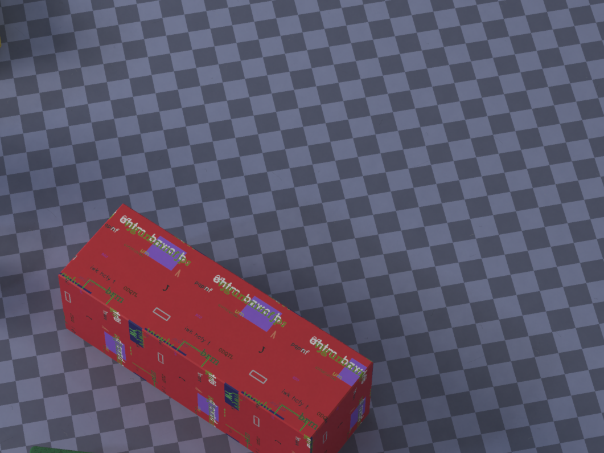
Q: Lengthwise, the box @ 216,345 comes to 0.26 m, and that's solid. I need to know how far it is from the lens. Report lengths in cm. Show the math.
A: Physical span = 26.0 cm, as given
Edges: (78, 251), (352, 433)
Span in pixels = √((352 - 78)² + (433 - 251)²) = 329 px
Focal length ≈ 2300 px
Distance from the camera = focal length · physical span / span in pixels = 2300 · 26.0 / 329 = 181.8 cm
